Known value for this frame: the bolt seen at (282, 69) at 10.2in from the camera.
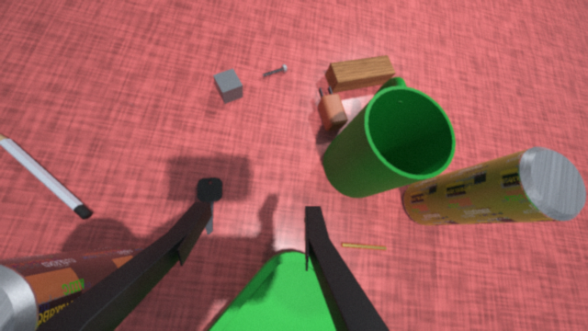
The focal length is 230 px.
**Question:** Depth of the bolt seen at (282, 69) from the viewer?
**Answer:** 10.2in

